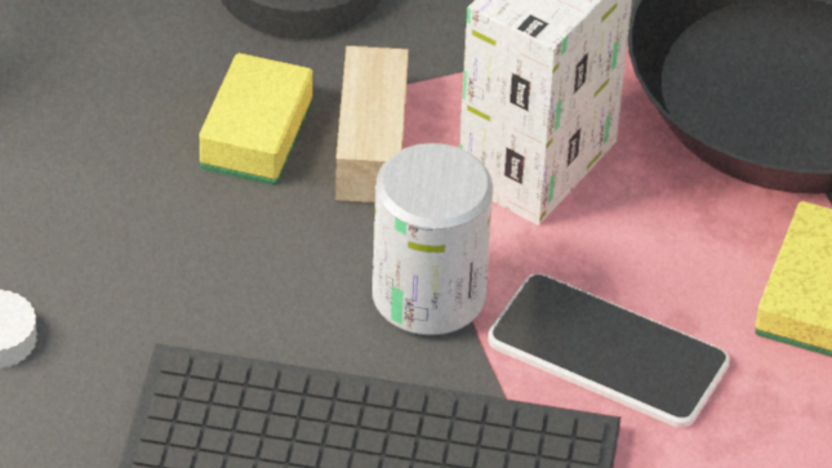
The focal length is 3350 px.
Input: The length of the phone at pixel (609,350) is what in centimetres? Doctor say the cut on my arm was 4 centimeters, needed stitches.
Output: about 14 centimeters
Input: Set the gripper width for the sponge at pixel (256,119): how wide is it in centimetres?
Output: about 6 centimeters
